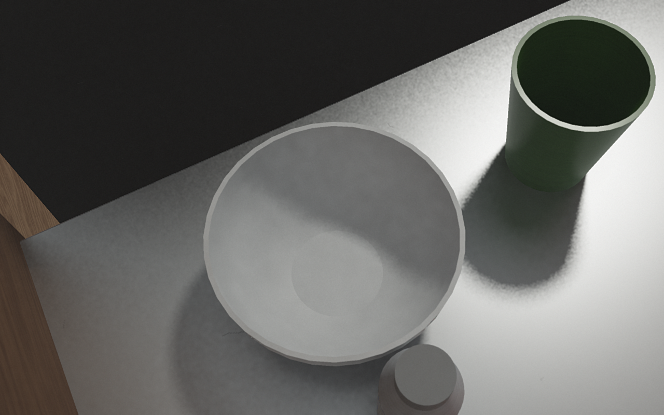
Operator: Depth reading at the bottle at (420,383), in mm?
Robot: Relative to the camera, the bottle at (420,383) sits at a depth of 367 mm.
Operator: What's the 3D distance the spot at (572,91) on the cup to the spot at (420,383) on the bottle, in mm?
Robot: The 3D distance between the spot at (572,91) on the cup and the spot at (420,383) on the bottle comes to 247 mm.
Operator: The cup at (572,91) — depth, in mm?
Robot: Seen from the camera, the cup at (572,91) lies at a depth of 511 mm.
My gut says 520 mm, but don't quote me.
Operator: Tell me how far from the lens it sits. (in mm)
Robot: The distance from the camera to the cup at (572,91) is 511 mm.
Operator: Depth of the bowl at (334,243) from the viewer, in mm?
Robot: The z-distance from the camera to the bowl at (334,243) is 505 mm.
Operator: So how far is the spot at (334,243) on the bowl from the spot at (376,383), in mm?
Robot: A straight line from the spot at (334,243) on the bowl to the spot at (376,383) would be 96 mm long.
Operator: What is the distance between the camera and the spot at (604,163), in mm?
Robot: The distance between the lens and the spot at (604,163) is 528 mm.
